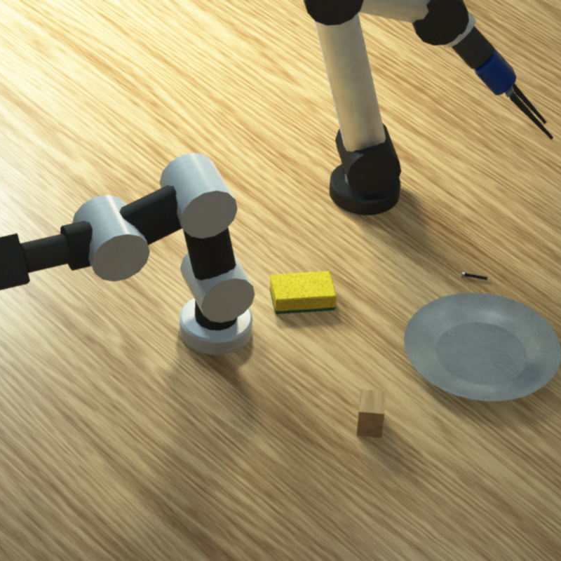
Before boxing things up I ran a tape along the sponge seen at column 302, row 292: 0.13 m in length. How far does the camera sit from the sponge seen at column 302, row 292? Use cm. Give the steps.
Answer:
Physical size: about 13.0 cm (your figure)
Opposite edges: (271, 294), (334, 290)
Size in pixels = sqrt((334 - 271)^2 + (294 - 290)^2) = 63 px
Focal length: about 1890 px
Depth = focal length * physical size / size in pixels = 1890 * 13.0 / 63 = 390.0 cm
